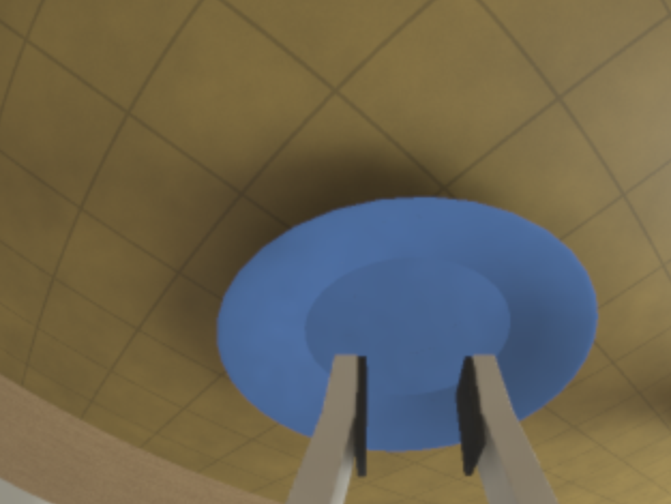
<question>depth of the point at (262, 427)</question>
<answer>~27 centimetres</answer>
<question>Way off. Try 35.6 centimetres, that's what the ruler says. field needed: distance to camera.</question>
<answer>35.6 centimetres</answer>
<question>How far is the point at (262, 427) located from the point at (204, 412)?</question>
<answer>~5.1 centimetres</answer>
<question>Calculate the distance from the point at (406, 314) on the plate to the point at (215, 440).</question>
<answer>~23.9 centimetres</answer>
